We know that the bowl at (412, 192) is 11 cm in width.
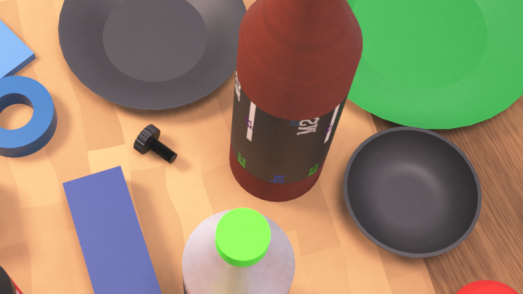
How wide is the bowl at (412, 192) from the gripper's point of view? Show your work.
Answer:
True span = 11.0 cm (from the question)
So the width is 11.0 cm.
